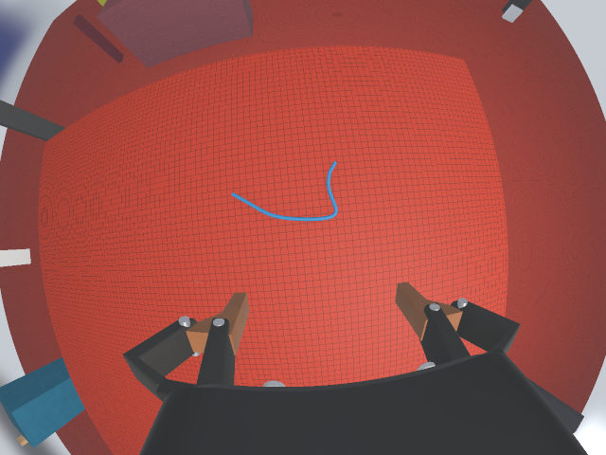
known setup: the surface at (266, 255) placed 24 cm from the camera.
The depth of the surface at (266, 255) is 24 cm.
